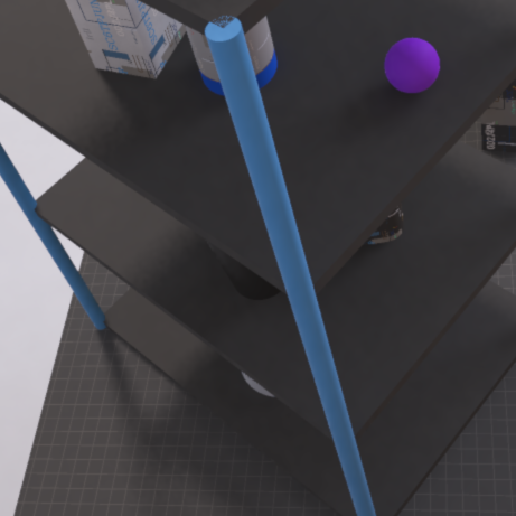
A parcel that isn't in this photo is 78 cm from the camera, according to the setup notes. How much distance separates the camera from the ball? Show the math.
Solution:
Physical size ≈ 3.9 cm
Edges: (384, 65), (439, 65)
Size in the image = 439 - 384 = 55 px
Focal length ≈ 960 px
Depth = focal length · physical size / size in the image = 960 · 3.9 / 55 = 68.1 cm
